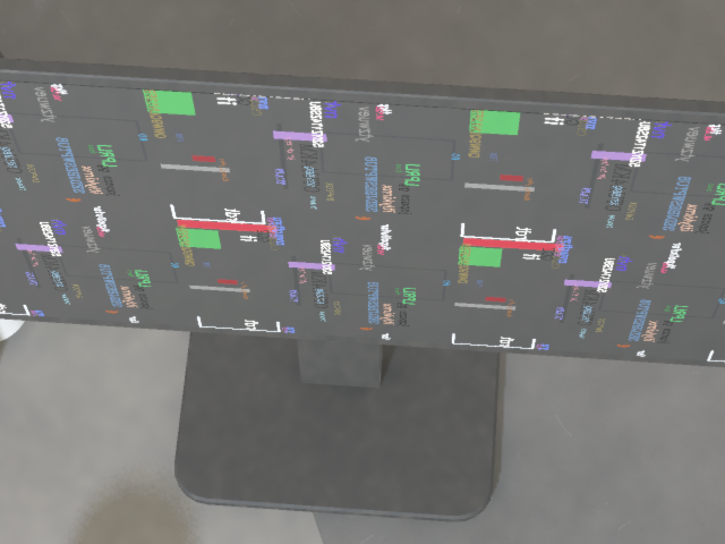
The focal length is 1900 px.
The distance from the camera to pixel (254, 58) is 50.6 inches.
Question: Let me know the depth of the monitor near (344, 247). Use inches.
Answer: ~38.2 inches

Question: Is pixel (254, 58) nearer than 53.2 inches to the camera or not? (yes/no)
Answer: yes

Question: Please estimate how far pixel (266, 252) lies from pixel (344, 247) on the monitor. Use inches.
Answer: ~1.7 inches

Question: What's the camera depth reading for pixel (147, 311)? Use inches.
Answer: ~42.1 inches

